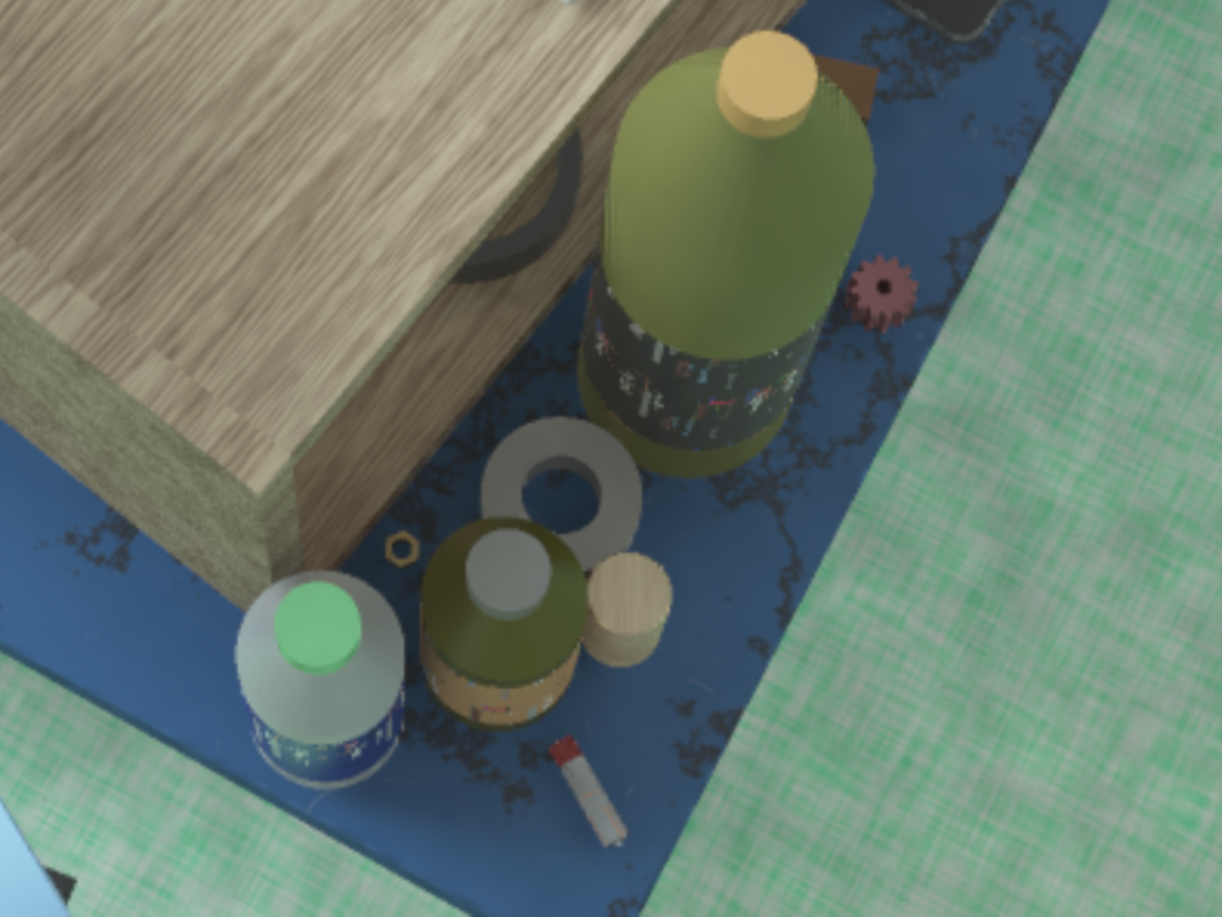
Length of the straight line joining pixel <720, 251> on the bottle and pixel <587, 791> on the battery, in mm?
274 millimetres
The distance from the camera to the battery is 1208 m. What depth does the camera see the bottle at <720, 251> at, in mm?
1037 millimetres
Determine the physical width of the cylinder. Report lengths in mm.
29 millimetres
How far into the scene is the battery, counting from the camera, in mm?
Roughly 1208 millimetres. The 1208 m figure must have the wrong number or unit.
